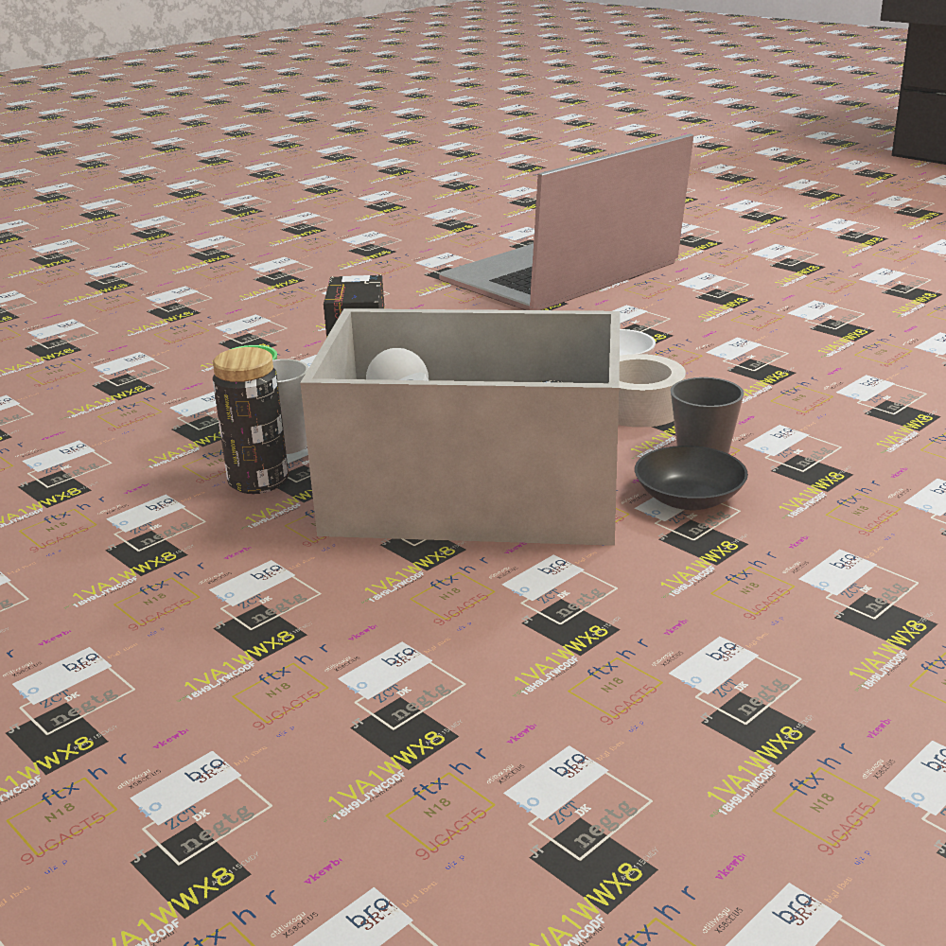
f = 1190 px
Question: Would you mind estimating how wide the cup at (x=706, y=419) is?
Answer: about 0.07m

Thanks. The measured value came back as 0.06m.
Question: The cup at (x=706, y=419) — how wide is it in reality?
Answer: 0.06m

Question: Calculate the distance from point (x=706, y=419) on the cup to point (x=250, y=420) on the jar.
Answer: about 0.42m

